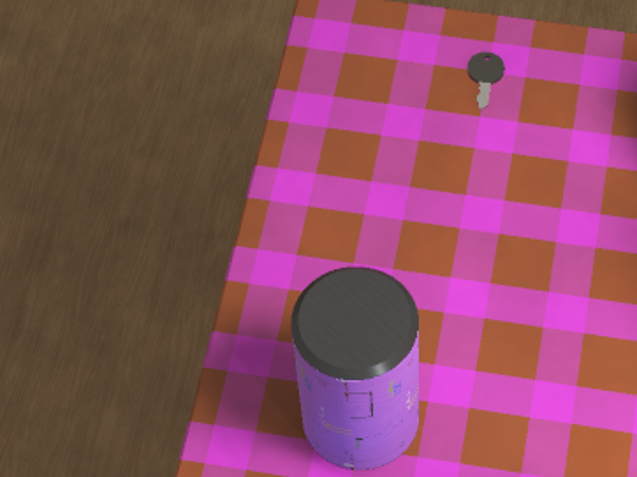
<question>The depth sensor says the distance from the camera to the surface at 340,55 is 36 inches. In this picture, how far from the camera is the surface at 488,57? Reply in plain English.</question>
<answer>36 inches.</answer>
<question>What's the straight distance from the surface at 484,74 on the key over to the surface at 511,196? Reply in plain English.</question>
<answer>It comes to 3 inches.</answer>
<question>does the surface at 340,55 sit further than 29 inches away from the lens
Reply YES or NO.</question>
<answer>YES</answer>
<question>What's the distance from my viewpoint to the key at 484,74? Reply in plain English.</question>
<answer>The depth is 35 inches.</answer>
